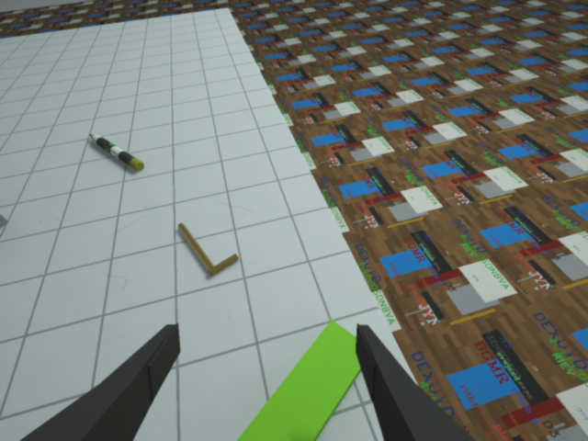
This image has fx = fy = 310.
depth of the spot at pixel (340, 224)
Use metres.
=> ~1.089 m
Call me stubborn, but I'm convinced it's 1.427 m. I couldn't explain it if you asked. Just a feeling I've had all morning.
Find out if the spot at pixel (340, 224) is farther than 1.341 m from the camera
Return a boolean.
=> false
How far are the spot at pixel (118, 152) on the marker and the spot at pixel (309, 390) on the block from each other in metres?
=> ~0.328 m
